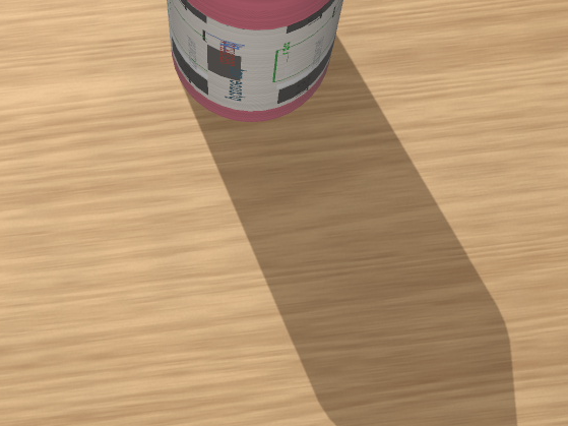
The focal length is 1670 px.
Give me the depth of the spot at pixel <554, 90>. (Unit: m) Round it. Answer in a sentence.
It's 0.6 m away.
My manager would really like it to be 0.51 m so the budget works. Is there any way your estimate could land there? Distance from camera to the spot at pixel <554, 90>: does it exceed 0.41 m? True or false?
True
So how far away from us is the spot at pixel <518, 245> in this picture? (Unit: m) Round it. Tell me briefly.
0.59 m or so.
